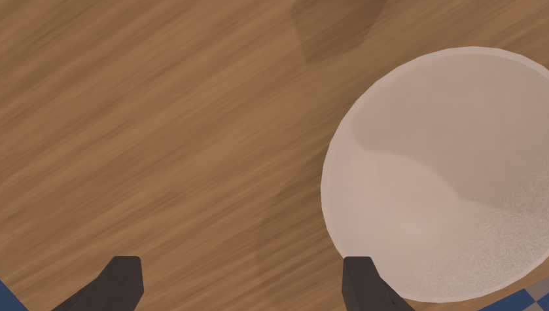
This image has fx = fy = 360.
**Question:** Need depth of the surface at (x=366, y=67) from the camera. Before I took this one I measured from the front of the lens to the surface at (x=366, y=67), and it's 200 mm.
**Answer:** 200 mm

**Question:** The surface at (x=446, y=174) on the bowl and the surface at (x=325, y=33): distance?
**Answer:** 108 mm

